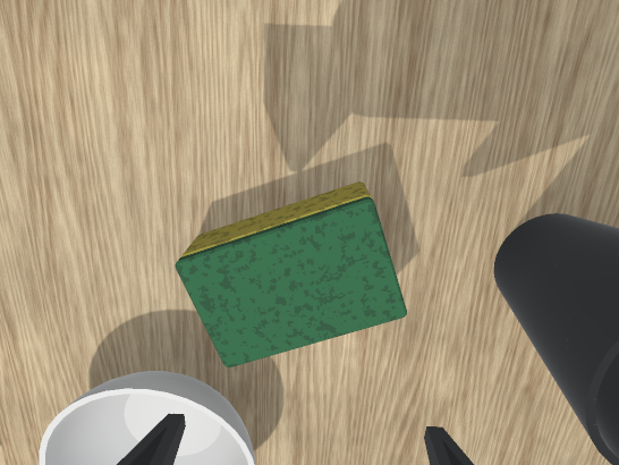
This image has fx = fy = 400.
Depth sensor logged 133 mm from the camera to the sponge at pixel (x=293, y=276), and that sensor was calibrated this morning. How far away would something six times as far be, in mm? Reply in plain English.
Going by the figure you gave, it's 798 mm.
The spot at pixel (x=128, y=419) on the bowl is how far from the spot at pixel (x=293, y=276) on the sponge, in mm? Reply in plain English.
It comes to 117 mm.
